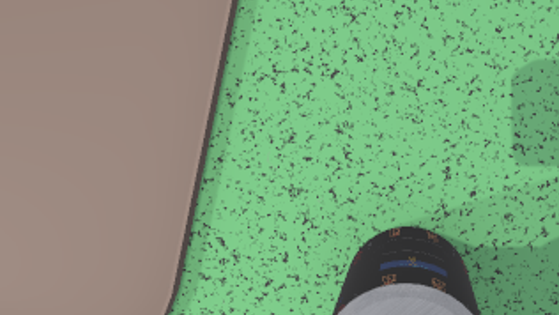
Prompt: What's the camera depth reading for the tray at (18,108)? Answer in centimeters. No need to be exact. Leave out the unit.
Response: 40

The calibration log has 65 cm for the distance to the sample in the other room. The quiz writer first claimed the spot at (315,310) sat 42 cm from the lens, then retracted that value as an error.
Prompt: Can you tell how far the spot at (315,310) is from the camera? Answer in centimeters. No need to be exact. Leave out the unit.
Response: 39

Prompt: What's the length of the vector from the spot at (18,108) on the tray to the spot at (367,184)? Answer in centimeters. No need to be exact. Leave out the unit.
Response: 19

